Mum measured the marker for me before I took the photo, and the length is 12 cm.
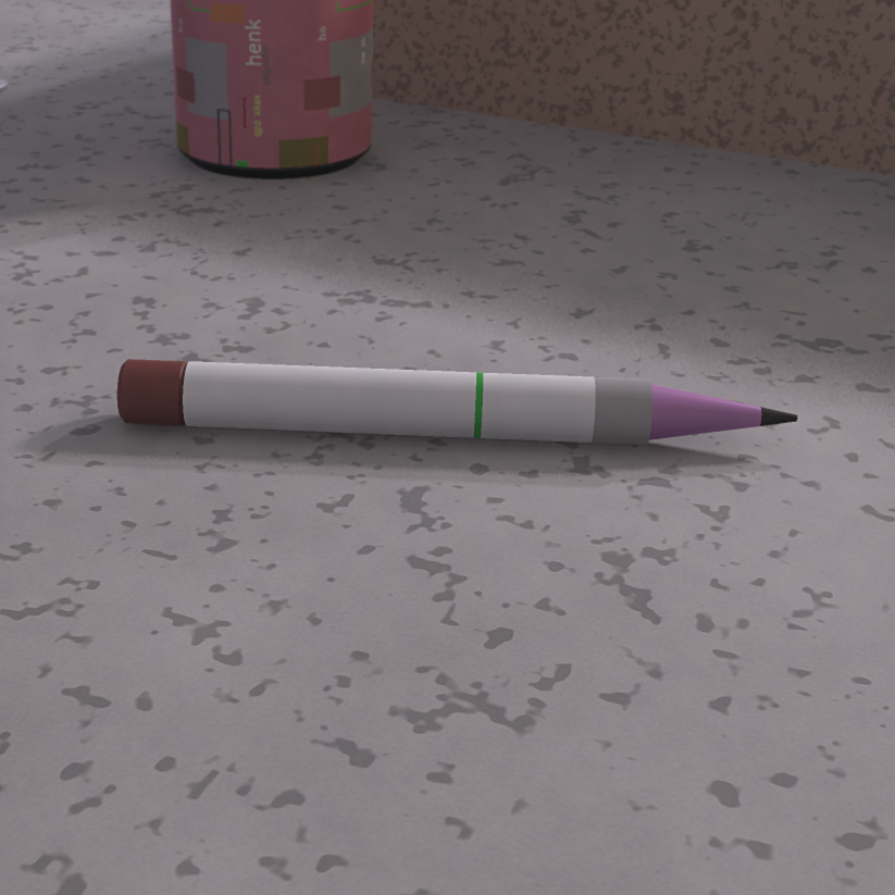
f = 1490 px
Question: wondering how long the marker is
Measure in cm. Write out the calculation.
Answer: Real span = 12.0 cm (your figure)
There's nothing to calculate: the length is 12.0 cm.
